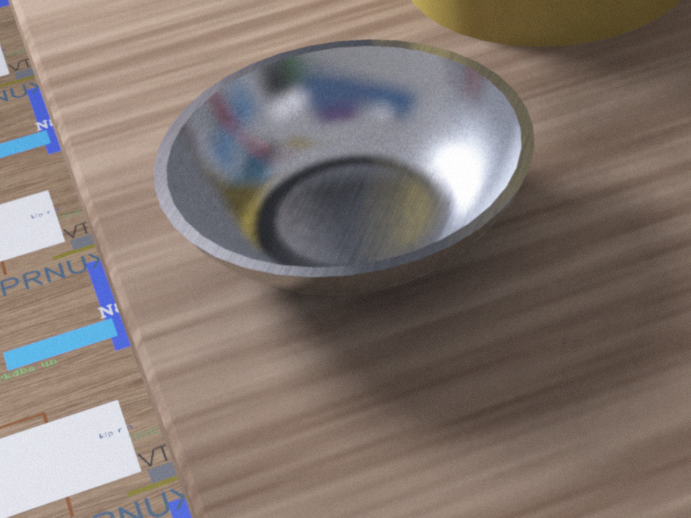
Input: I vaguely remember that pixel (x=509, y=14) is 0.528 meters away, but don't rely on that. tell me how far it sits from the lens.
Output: Approximately 0.411 meters
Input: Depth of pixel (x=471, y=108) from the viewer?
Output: Approximately 0.37 meters
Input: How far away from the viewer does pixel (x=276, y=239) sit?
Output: Approximately 0.361 meters
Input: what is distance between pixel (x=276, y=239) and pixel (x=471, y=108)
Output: Approximately 0.058 meters
